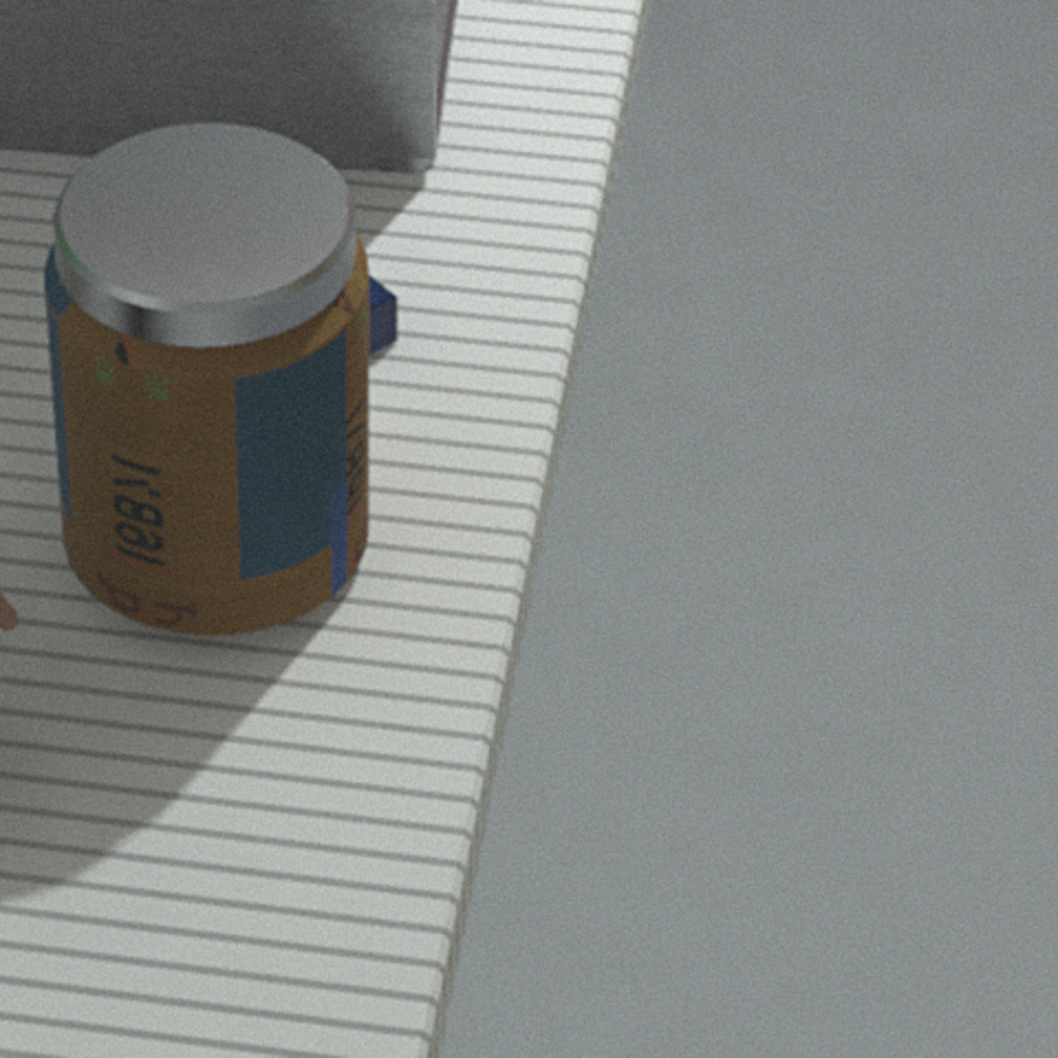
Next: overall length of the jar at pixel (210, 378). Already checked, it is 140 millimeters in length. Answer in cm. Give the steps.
Physical size = 14.0 cm (your figure)
Answer: 14.0 cm
